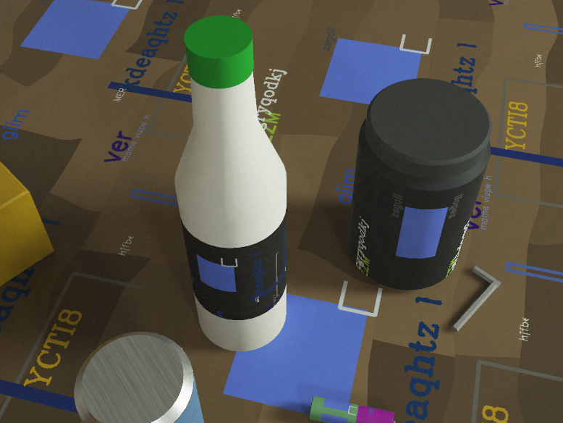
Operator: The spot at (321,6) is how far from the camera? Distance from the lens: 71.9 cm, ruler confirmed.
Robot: 71.9 cm.
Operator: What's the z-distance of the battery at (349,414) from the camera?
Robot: 44.1 cm.
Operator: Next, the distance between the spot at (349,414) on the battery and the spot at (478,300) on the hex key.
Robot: 12.7 cm.
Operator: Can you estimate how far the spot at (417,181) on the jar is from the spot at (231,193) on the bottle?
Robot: 11.8 cm.
